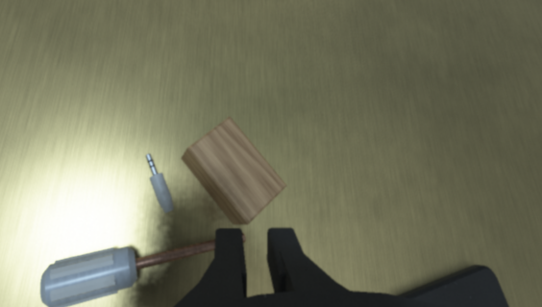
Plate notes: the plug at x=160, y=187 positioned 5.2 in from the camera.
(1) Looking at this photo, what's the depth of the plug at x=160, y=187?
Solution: 5.2 in
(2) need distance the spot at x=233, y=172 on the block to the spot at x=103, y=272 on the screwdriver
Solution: 2.5 in
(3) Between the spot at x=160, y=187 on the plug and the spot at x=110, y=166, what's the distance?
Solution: 1 in
